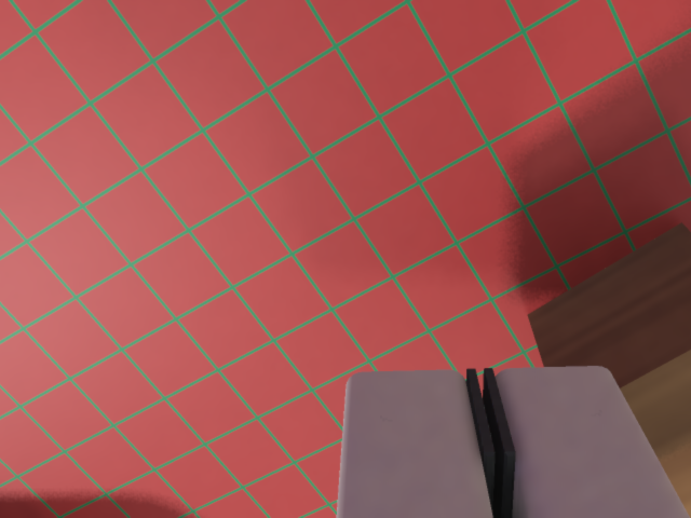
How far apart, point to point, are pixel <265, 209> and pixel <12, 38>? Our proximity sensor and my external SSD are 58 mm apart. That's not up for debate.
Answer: 39 mm.
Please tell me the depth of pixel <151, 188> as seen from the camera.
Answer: 106 mm.
